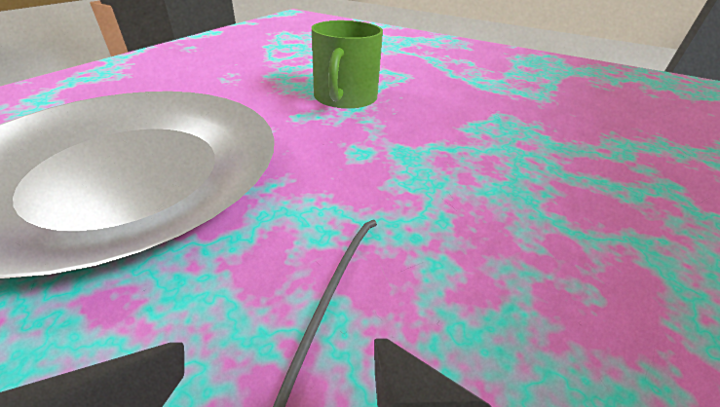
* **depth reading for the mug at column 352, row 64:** 37.9 cm
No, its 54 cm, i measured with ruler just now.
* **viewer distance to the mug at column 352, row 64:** 54 cm
